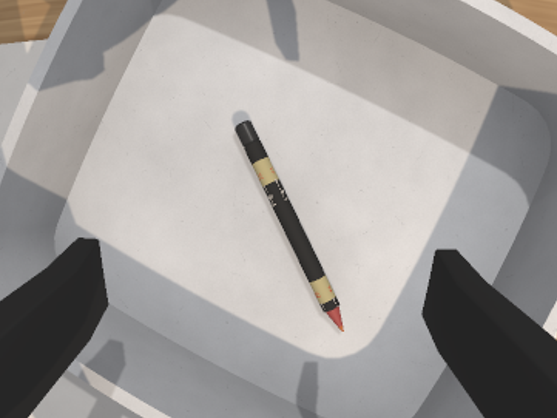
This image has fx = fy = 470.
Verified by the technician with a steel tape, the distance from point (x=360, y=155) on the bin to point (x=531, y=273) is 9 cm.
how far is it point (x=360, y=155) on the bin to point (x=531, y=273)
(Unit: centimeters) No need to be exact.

9 cm

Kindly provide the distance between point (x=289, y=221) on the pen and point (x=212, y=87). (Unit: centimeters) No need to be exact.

7 cm

